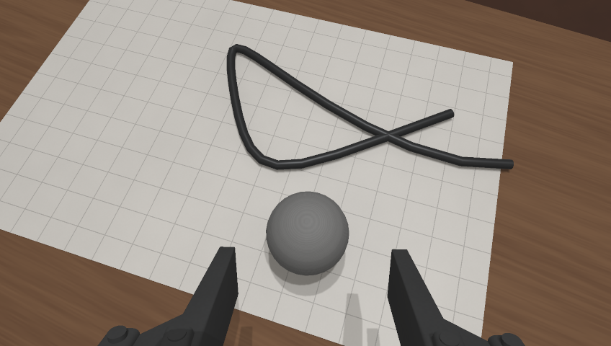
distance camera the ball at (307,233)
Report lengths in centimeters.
17.3
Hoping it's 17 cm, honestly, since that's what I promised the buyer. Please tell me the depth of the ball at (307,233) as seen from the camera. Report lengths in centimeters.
17.3
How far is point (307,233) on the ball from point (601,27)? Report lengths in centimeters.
62.5
